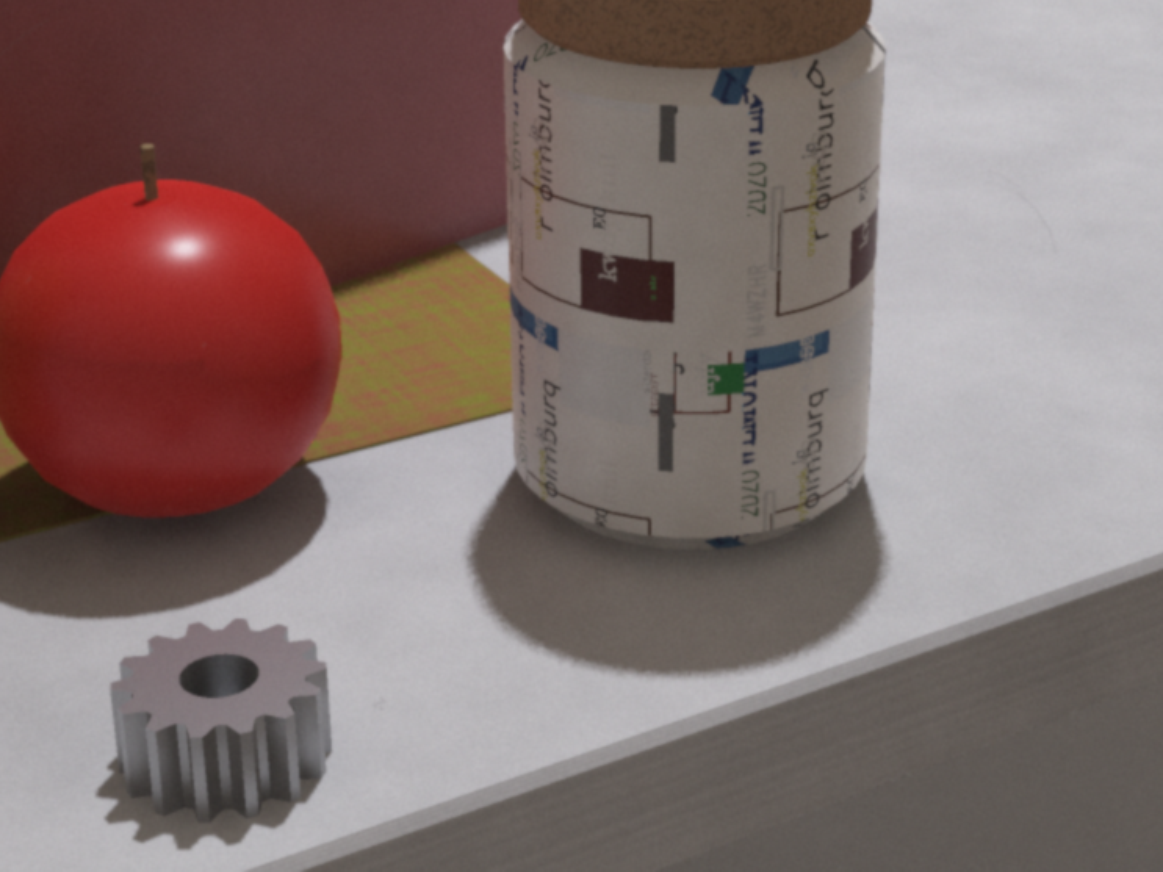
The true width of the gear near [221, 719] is 3.3 cm.
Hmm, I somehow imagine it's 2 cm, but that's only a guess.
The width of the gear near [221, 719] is 3.3 cm.
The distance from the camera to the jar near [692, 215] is 40.2 cm.
